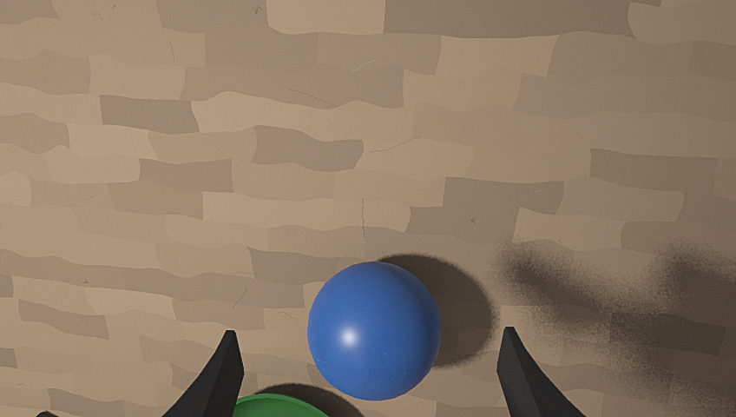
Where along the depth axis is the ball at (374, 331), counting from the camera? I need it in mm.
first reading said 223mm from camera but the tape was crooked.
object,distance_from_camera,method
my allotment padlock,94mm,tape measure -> 184mm
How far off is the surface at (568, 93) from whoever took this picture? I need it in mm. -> 206mm
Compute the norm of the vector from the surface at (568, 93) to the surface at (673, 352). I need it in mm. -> 153mm
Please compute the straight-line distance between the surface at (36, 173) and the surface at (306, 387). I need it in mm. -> 208mm
